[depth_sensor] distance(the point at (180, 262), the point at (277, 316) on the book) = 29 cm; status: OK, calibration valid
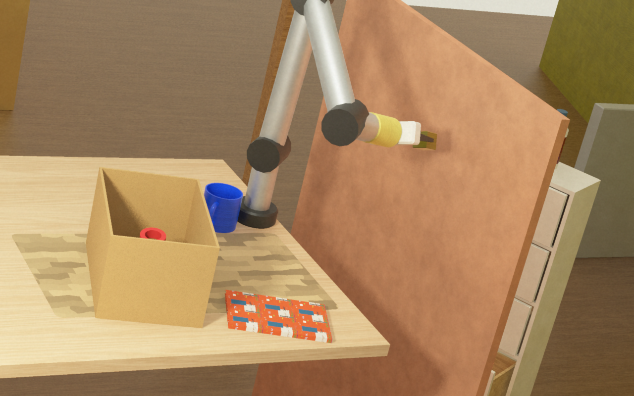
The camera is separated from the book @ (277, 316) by 315 cm.
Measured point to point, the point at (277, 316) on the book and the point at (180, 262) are 29 cm apart.
